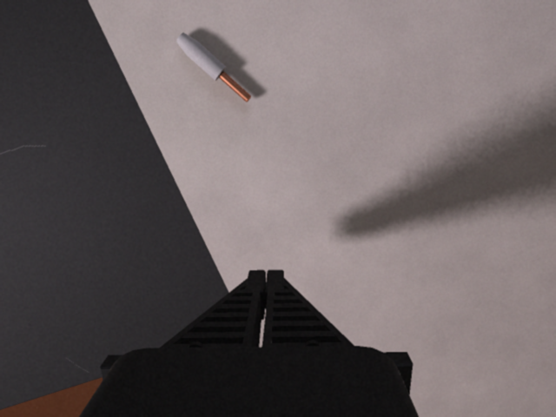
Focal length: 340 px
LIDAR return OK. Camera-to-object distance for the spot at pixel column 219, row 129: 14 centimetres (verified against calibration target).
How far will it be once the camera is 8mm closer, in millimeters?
132
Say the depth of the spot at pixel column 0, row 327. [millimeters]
168
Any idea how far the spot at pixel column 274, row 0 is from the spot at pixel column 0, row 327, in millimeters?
196
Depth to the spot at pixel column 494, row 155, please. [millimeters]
146
